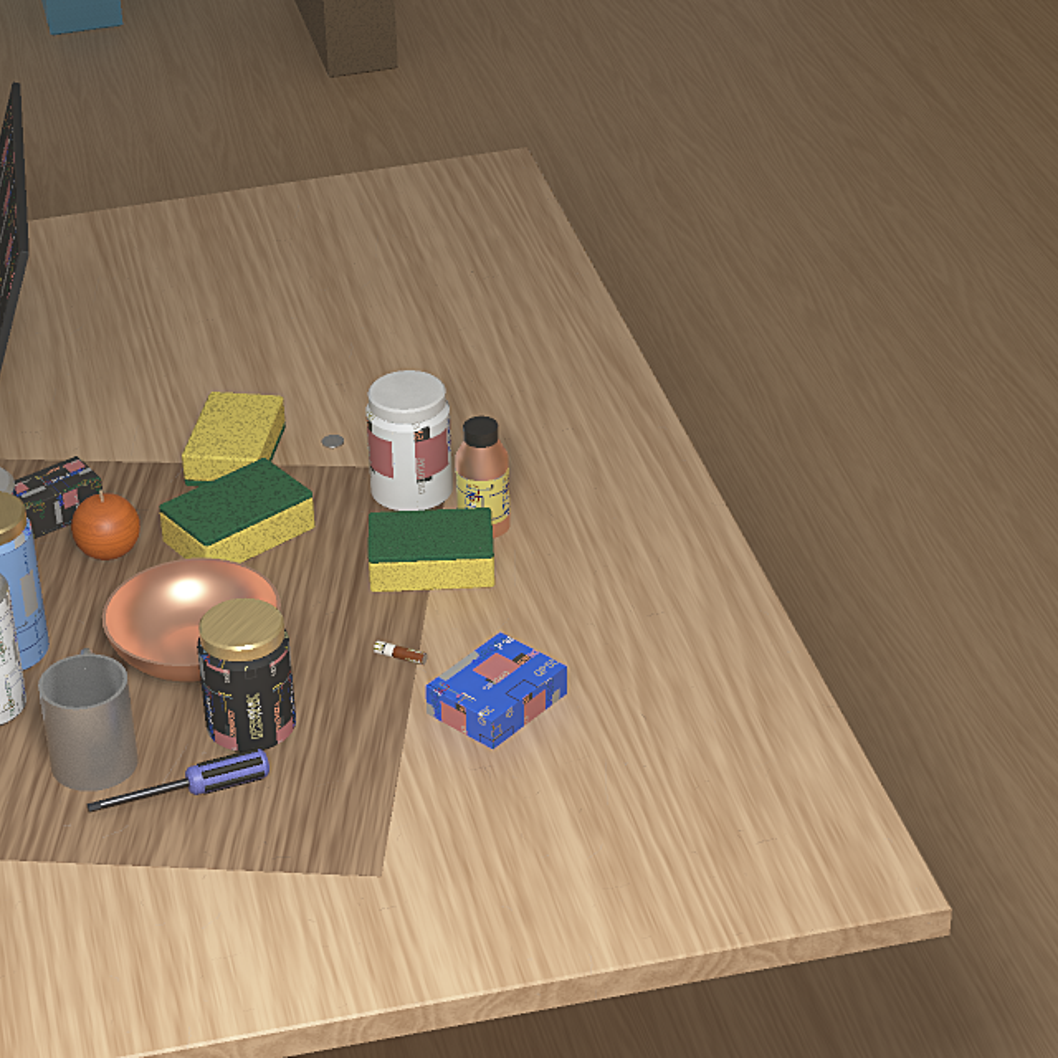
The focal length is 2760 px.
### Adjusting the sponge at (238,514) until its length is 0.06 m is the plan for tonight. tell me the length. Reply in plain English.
0.13 m end to end.

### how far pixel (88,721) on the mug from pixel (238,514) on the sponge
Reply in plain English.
0.33 m

